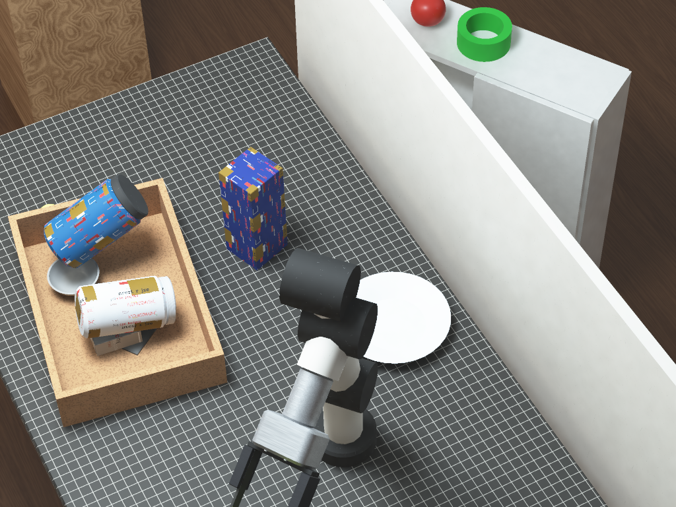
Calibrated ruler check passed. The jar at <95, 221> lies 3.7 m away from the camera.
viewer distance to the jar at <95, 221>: 3.7 m.
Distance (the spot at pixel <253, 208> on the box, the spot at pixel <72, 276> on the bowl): 0.47 m.
